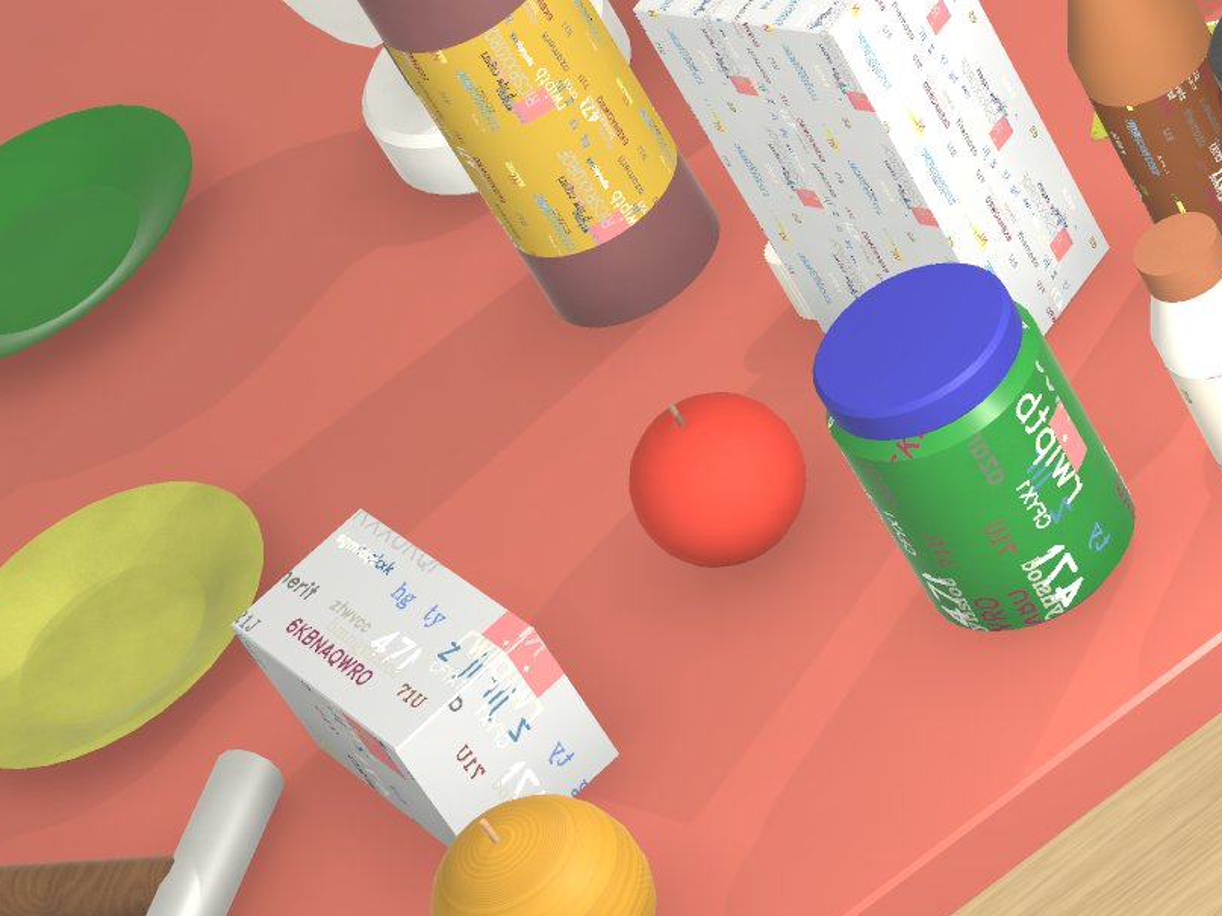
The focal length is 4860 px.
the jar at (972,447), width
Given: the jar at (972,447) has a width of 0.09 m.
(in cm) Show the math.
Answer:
Real size = 9.0 cm, as given
No estimate is needed, so the answer is 9.0 cm.
